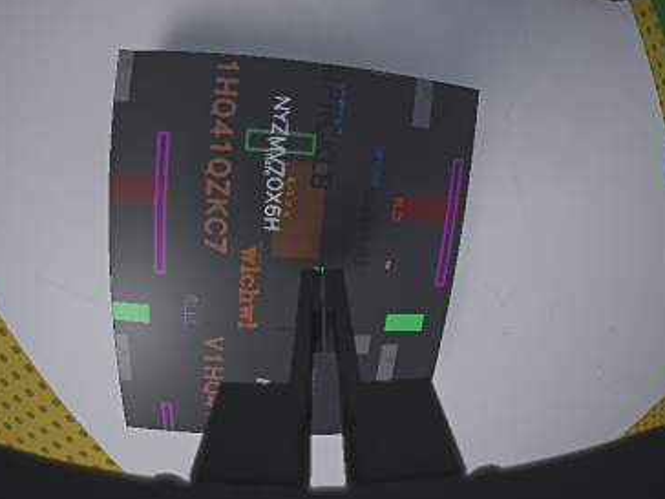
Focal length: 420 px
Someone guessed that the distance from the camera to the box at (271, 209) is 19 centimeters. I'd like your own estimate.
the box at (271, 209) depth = 13.6 centimeters
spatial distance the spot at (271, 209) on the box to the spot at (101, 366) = 12.2 centimeters
